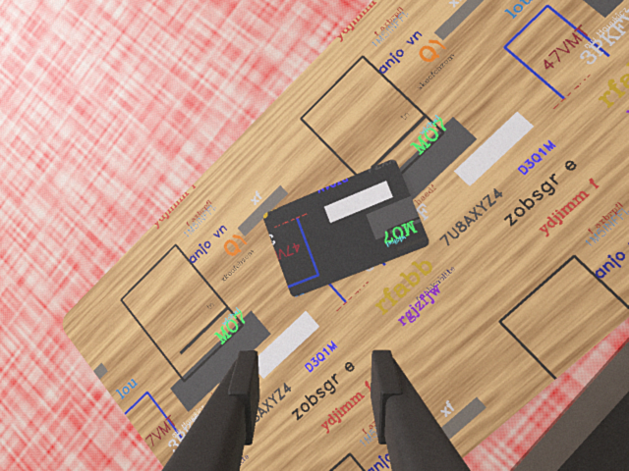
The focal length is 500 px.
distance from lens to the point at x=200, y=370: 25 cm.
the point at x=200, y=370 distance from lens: 25 cm.
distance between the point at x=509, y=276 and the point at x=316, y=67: 13.5 cm.
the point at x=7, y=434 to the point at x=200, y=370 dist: 12.1 cm.
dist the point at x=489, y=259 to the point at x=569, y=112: 7.3 cm.
